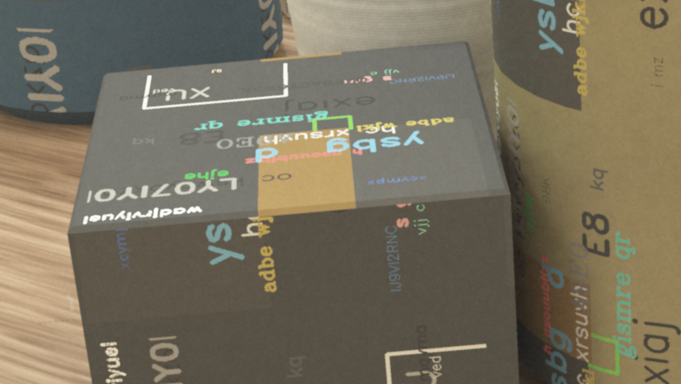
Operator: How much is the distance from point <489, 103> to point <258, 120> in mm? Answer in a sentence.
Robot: I get 73 millimeters.
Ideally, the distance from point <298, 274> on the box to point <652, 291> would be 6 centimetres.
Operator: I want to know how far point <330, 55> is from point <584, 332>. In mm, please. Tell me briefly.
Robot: About 73 millimeters.
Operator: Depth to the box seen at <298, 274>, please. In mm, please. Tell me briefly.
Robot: Maybe 283 millimeters.
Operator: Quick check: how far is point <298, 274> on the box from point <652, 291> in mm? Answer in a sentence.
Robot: I'd say 57 millimeters.
